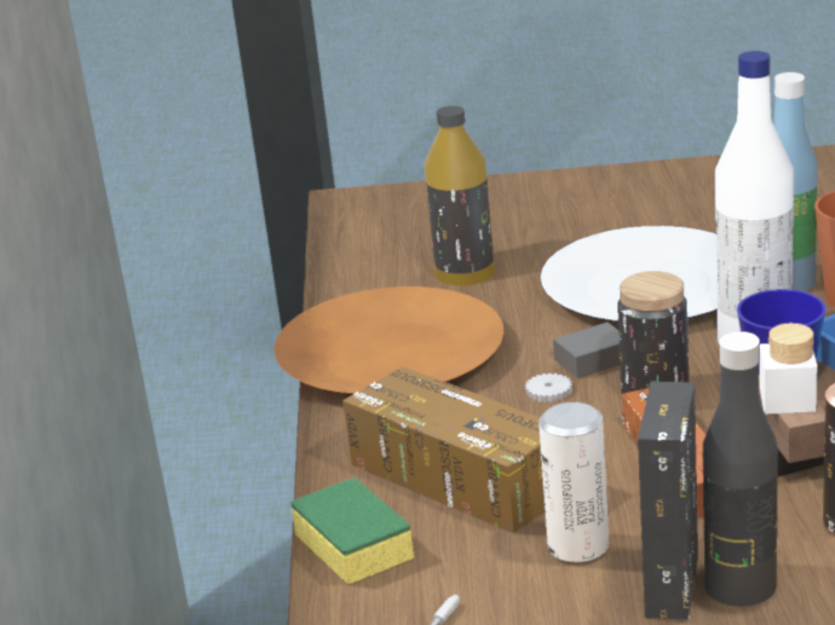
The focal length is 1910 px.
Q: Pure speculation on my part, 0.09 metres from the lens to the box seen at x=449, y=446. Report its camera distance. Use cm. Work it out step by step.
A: True size ≈ 10.5 cm
Opposite edges: (426, 496), (470, 392)
Apparent size = √((470 - 426)² + (496 - 392)²) = 113 px
Distance from the camera = focal length × true size / apparent size = 1910 × 10.5 / 113 = 177.5 cm
